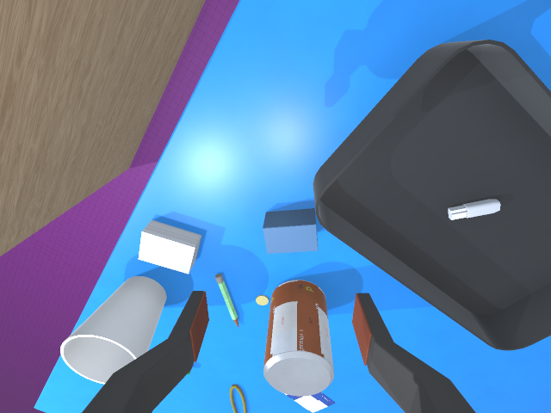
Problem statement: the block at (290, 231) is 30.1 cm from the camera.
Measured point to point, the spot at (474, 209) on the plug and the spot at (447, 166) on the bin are 5.5 cm apart.
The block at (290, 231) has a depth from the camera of 30.1 cm.
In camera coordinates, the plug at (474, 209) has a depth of 29.8 cm.
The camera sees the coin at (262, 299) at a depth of 39.8 cm.
